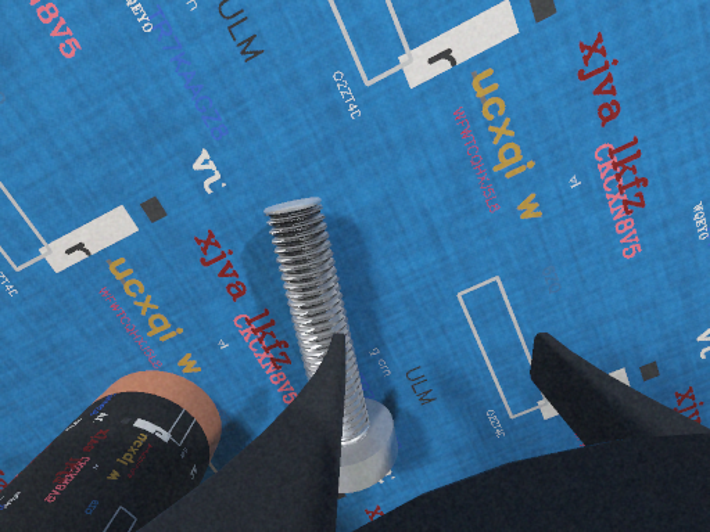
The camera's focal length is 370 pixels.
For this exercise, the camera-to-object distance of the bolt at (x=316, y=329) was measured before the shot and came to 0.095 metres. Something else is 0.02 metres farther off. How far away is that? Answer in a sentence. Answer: That comes to 0.115 metres.
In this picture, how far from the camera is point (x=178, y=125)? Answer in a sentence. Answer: The camera is 0.1 metres from point (x=178, y=125).
